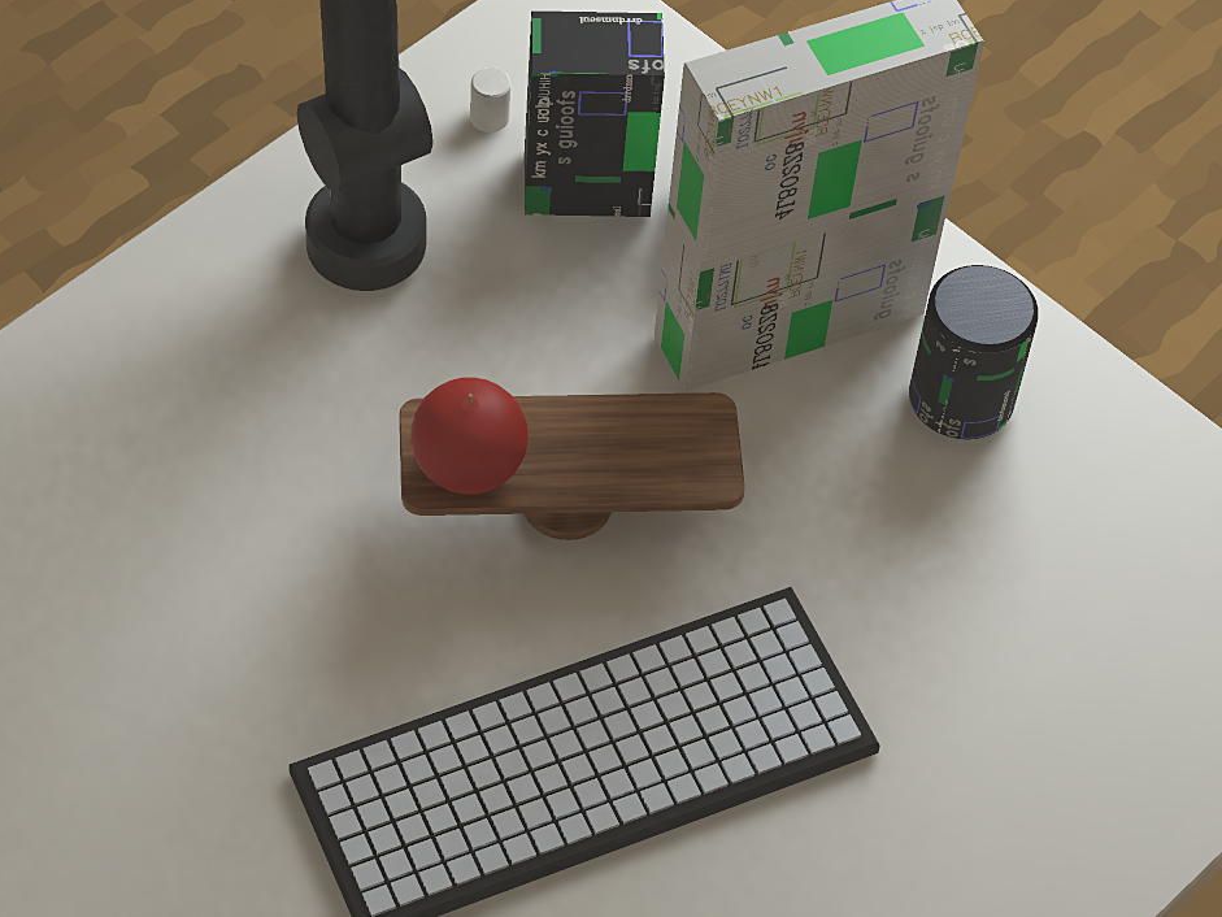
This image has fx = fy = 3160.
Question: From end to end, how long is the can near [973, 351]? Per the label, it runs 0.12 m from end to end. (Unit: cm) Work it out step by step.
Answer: Physical size ≈ 12.0 cm (from the question)
No estimate is needed, so the answer is 12.0 cm.
